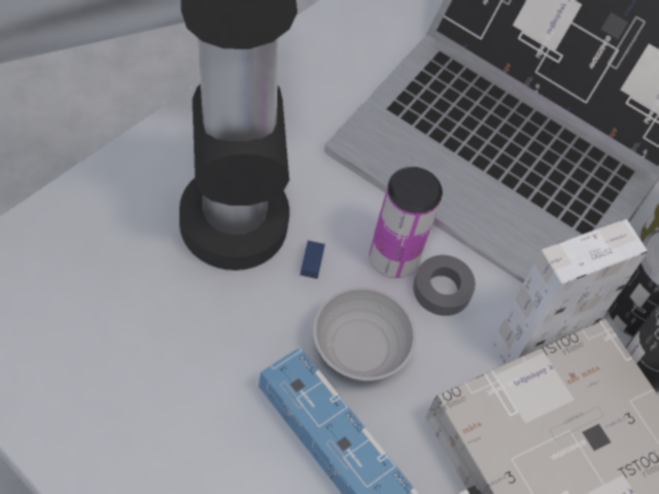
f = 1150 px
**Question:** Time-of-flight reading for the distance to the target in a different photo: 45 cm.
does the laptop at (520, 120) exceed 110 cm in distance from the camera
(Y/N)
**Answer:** Y

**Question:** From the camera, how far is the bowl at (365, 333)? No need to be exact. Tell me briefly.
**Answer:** 115 cm.

